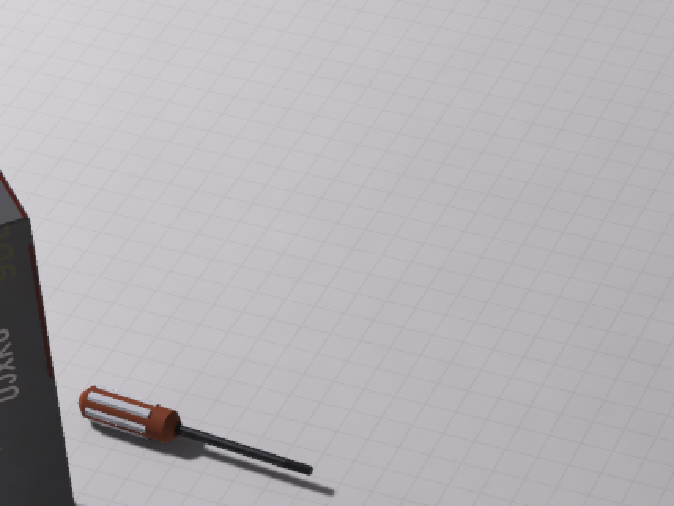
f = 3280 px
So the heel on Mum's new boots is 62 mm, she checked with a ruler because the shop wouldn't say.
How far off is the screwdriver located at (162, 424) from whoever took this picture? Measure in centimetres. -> about 120.9 cm
